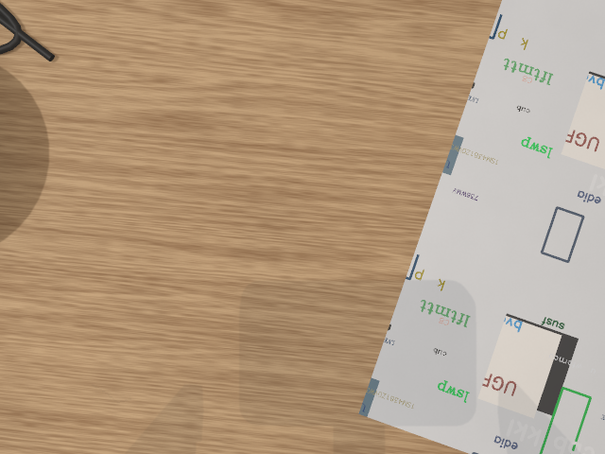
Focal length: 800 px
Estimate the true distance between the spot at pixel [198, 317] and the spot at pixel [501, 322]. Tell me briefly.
The distance is about 140 mm.
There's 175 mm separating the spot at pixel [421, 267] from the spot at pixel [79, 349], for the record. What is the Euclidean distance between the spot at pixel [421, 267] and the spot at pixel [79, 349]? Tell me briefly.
I get 175 mm.
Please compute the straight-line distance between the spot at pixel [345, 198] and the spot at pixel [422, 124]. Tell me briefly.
I get 53 mm.
